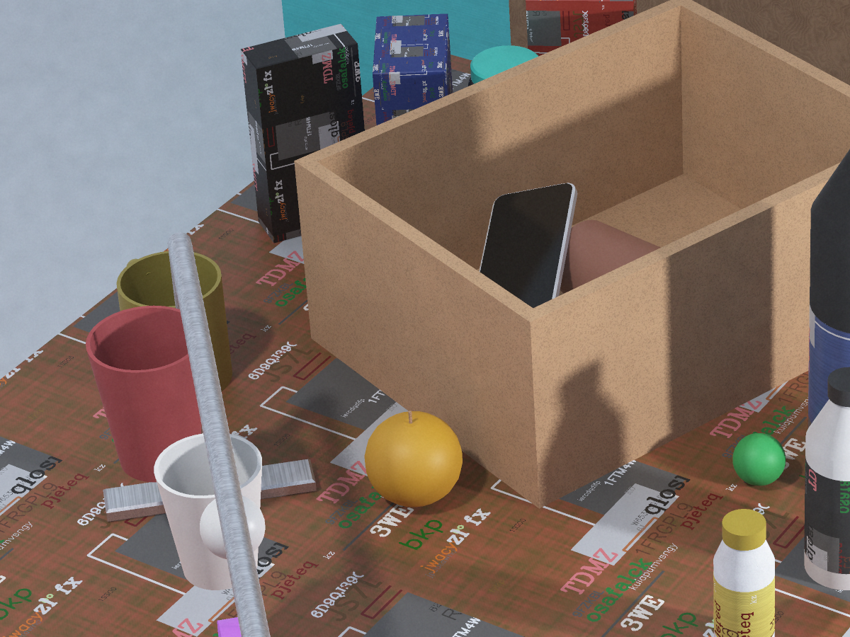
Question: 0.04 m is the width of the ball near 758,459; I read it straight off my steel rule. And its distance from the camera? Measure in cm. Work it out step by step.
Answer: Real size ≈ 4.0 cm (as stated)
Endpoints: (732, 459), (785, 459)
Size in the image = 785 − 732 = 53 px
Focal length ≈ 3150 px
Depth = focal length × real size / size in the image = 3150 × 4.0 / 53 = 237.7 cm
